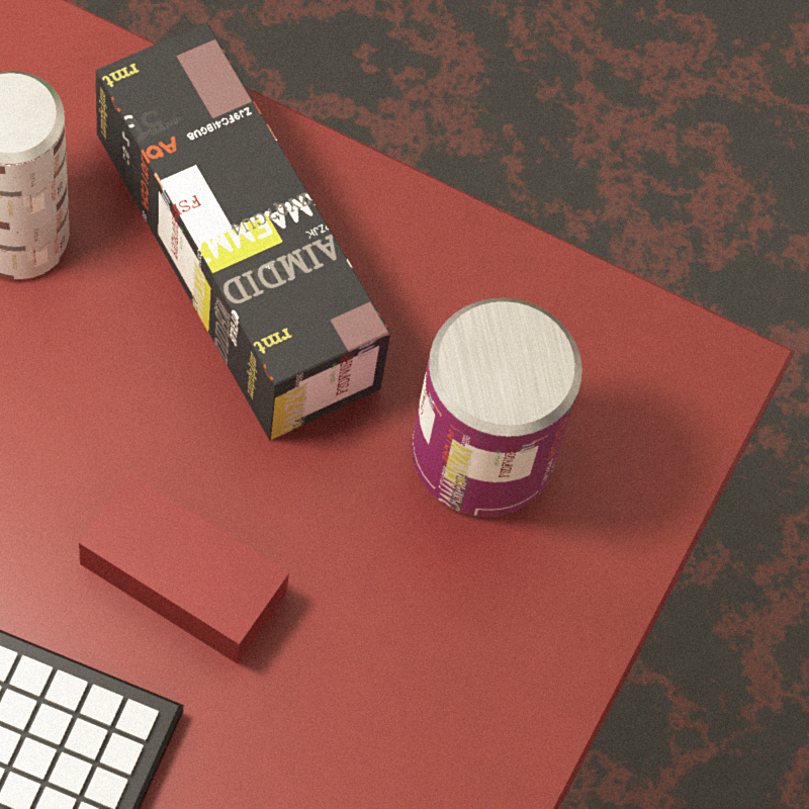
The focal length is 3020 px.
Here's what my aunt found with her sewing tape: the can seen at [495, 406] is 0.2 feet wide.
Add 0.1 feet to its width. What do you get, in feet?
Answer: 0.3 feet
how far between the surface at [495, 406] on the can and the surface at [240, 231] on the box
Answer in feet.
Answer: roughly 0.5 feet
